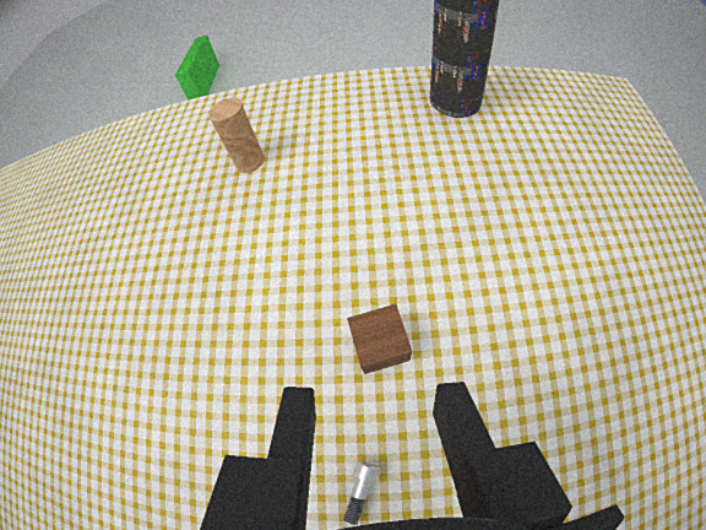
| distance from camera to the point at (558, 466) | 18 centimeters. |
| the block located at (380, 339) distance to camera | 21 centimeters. |
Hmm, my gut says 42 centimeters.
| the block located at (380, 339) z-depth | 21 centimeters. |
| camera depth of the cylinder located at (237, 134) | 27 centimeters. |
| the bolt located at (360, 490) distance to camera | 18 centimeters. |
